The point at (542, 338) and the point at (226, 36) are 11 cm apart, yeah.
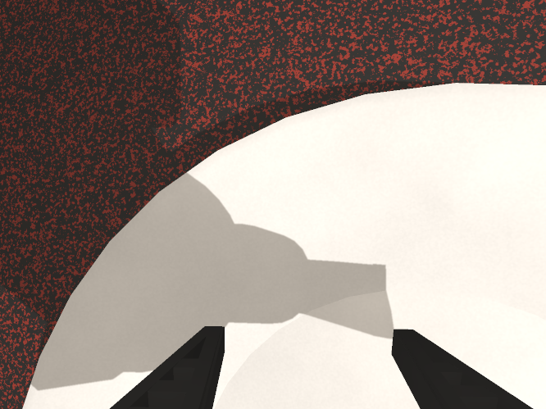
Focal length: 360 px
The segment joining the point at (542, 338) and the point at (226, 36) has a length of 11 cm.
